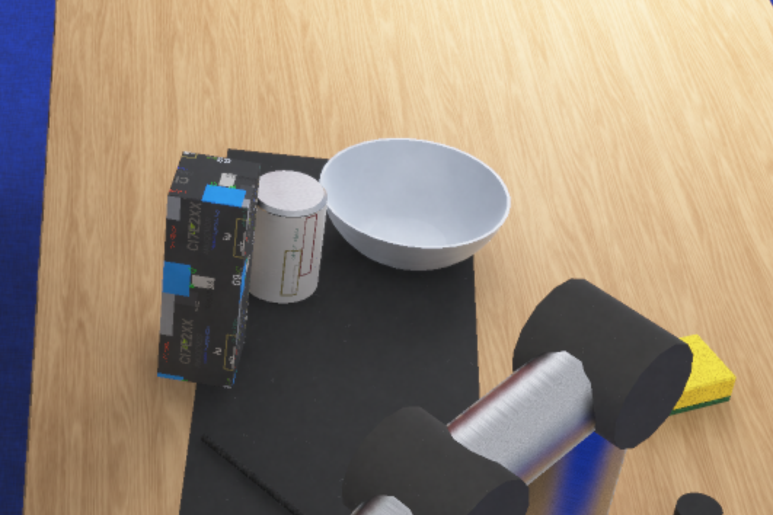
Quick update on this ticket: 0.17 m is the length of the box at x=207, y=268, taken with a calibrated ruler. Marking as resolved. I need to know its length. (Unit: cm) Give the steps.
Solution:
Physical span = 17.0 cm (as stated)
There's nothing to calculate: the length is 17.0 cm.
